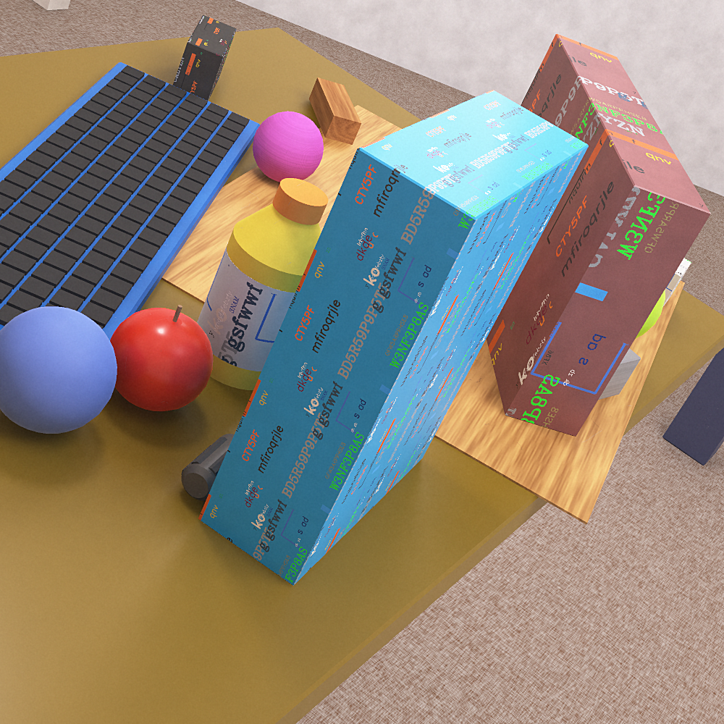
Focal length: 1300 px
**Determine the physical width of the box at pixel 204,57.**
1.3 in

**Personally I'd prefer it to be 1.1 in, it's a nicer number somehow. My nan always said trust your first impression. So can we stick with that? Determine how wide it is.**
1.3 in

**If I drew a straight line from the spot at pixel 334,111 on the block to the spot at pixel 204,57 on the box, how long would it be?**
5.2 in

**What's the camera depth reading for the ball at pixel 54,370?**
25.5 in

